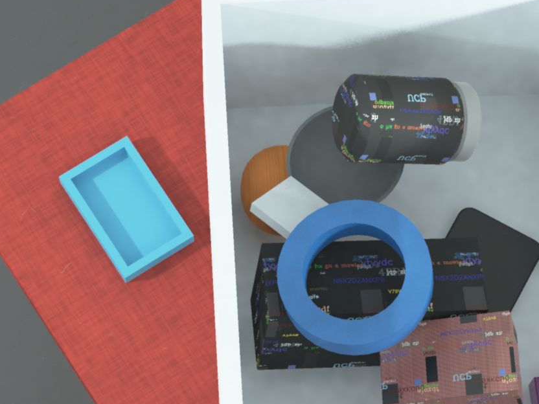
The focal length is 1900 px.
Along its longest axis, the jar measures 0.4 ft.
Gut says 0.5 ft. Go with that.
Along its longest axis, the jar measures 0.4 ft.
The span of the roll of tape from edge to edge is 0.4 ft.
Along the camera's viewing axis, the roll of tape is 4.5 ft out.
